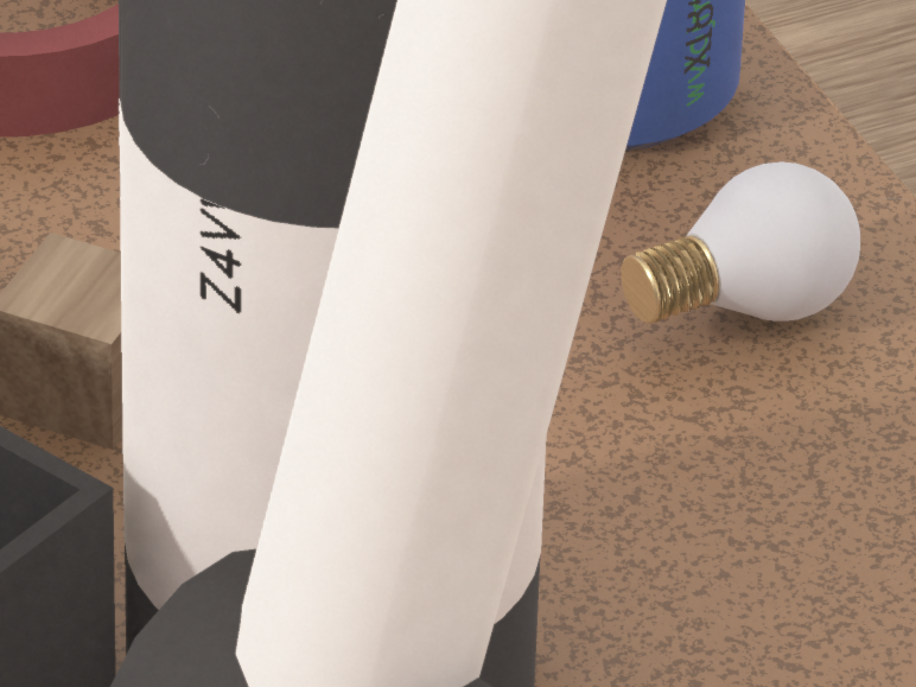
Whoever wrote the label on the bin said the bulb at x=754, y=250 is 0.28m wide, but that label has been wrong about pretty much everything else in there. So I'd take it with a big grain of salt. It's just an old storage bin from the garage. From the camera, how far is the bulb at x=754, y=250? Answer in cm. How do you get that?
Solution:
True size ≈ 3.1 cm
Endpoints: (739, 175), (741, 311)
Size in the image = √((741 − 739)² + (311 − 175)²) = 136 px
Focal length ≈ 5900 px
Distance = focal length × true size ÷ size in the image = 5900 × 3.1 ÷ 136 = 134.5 cm
